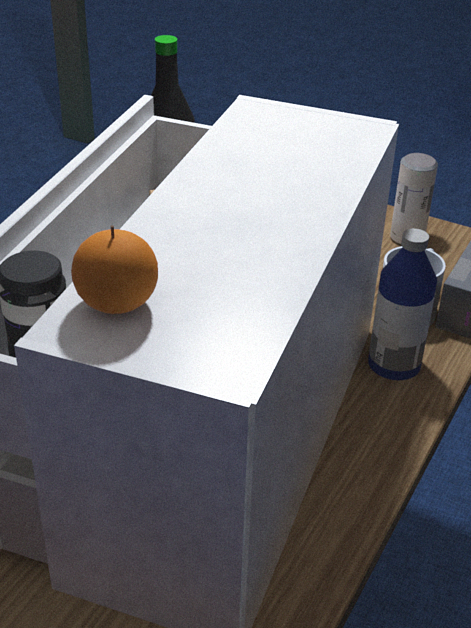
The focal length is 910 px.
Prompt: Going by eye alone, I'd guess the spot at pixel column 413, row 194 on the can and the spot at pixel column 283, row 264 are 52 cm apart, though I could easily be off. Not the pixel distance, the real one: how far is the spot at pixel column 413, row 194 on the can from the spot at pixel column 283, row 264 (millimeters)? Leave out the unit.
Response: 587

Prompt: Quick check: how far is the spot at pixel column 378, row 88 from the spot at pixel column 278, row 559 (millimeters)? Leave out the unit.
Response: 3104

